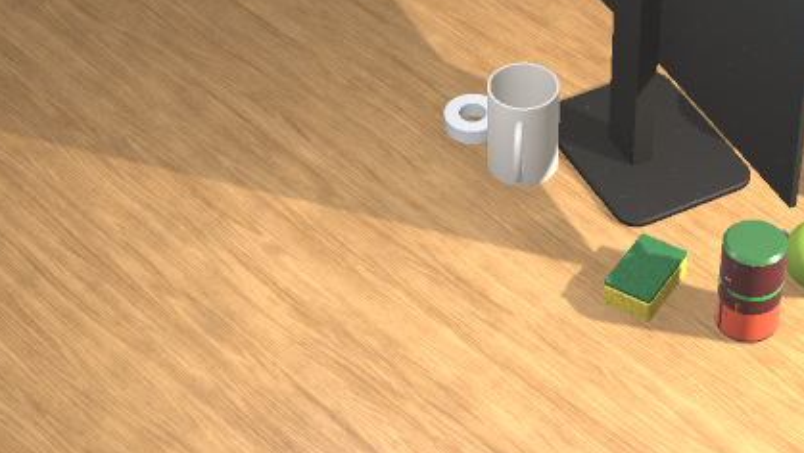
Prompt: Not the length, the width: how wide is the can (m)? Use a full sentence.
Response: The width of the can is 0.06 meters.

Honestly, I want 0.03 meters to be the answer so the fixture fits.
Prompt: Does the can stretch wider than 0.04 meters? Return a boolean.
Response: true

